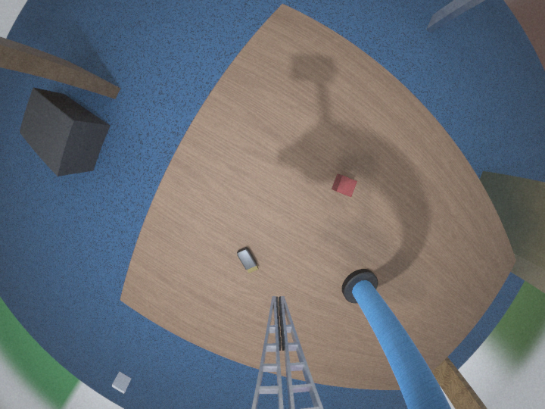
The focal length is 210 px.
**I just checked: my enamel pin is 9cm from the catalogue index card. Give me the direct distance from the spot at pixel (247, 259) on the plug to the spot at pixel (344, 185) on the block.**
24cm.

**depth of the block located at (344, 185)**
38cm.

